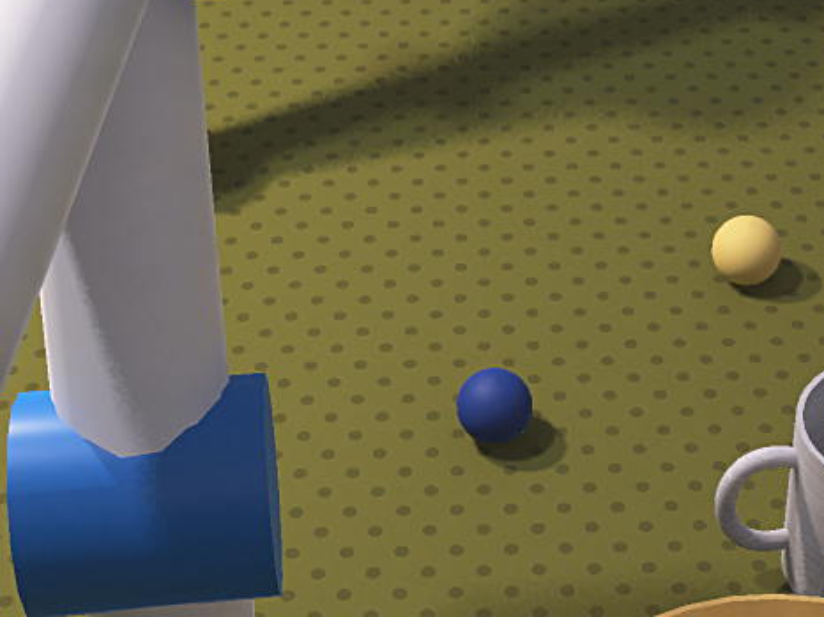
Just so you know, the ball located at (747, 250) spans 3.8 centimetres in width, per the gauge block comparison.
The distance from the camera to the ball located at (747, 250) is 114.1 centimetres.
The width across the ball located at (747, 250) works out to 3.8 centimetres.
